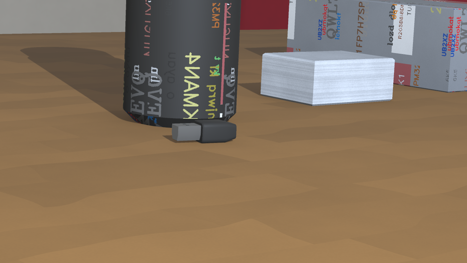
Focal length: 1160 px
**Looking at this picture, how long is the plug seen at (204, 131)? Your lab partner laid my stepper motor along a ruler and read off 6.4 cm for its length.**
3.2 cm

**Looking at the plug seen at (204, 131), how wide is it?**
1.1 cm

